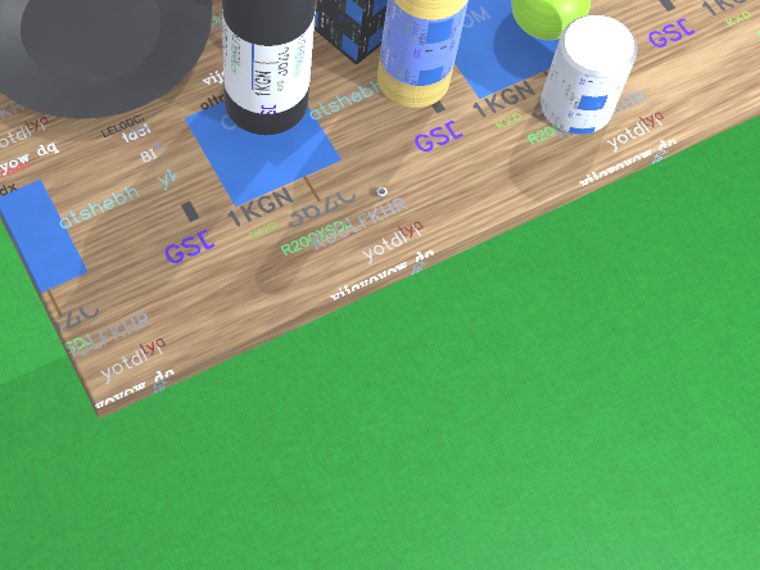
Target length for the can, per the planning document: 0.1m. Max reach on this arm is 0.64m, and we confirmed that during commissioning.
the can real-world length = 0.12m
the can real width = 0.07m
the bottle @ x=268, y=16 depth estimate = 1.32m
